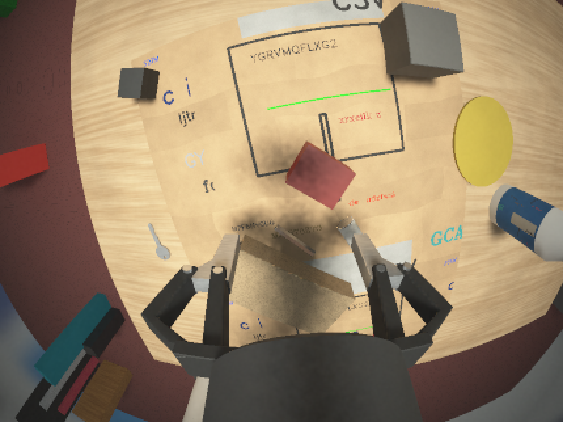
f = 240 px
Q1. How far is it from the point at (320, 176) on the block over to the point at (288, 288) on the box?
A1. I get 0.12 meters.

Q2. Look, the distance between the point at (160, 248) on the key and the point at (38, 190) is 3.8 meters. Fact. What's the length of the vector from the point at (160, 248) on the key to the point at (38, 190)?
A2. It's 3.8 meters.

